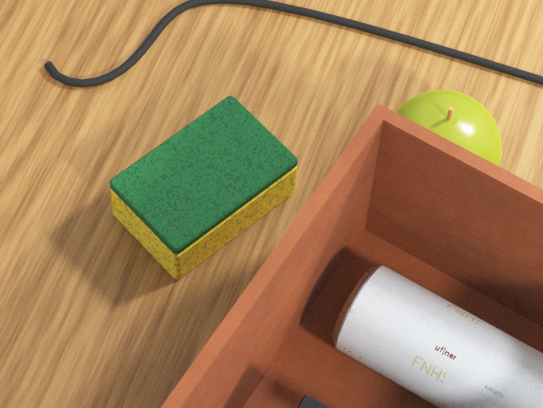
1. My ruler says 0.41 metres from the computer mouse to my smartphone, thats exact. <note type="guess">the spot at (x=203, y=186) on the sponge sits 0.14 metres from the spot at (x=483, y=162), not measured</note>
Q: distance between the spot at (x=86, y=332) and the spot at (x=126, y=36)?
~0.208 metres
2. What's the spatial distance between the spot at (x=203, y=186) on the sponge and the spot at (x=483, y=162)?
~0.171 metres
